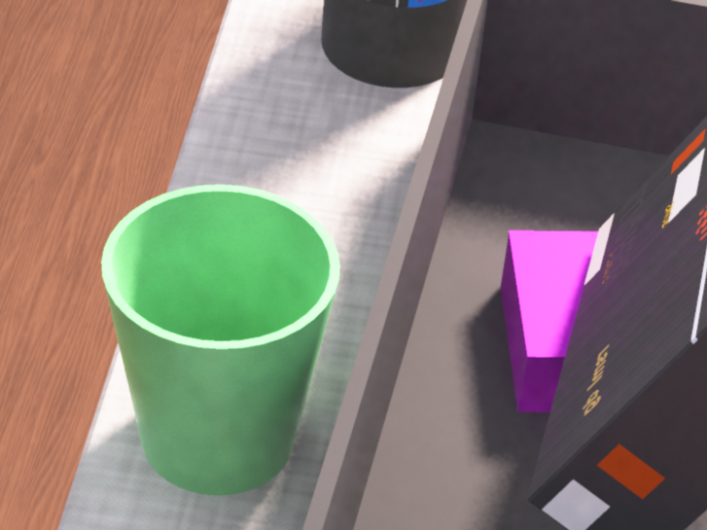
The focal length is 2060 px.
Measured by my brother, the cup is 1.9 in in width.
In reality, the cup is 1.9 in wide.
